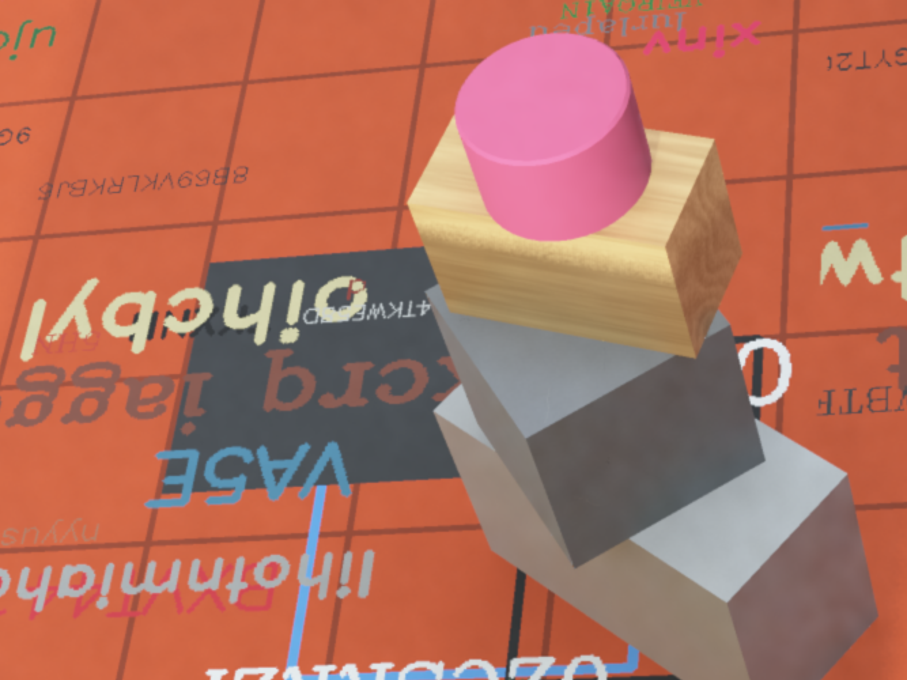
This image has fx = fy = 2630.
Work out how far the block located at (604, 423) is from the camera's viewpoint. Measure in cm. 50.1
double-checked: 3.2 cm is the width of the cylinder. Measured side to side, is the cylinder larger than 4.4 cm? Nope
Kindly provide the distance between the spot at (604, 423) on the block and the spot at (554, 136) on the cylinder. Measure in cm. 6.5
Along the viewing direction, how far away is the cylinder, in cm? 46.6
